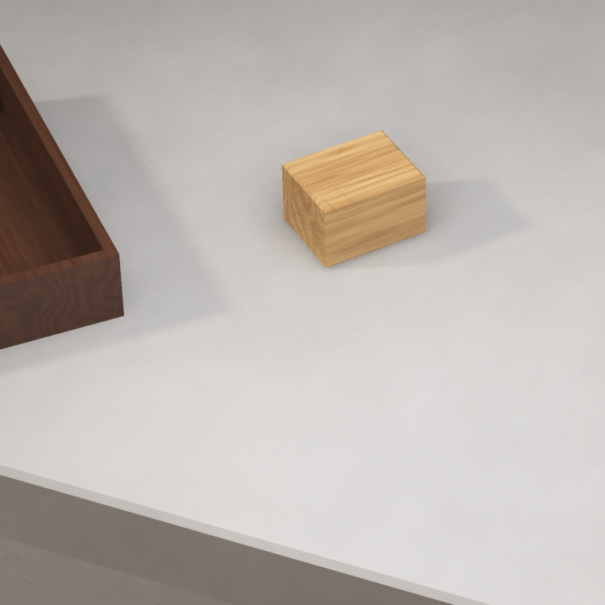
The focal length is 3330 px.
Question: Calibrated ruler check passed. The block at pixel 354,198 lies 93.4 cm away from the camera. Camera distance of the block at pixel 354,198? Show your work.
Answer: Depth ≈ 93.4 cm, as given
Answer: 93.4 cm
